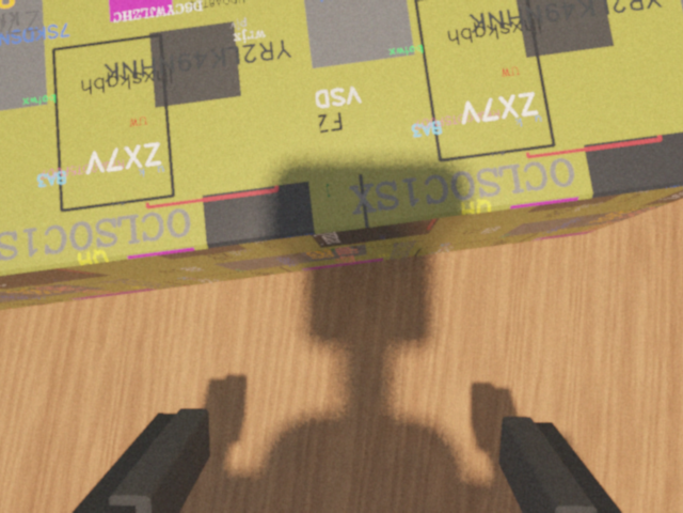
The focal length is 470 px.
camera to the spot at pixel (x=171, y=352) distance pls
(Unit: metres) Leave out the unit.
0.158

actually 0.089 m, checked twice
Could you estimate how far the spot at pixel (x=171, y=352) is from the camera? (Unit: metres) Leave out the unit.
0.089

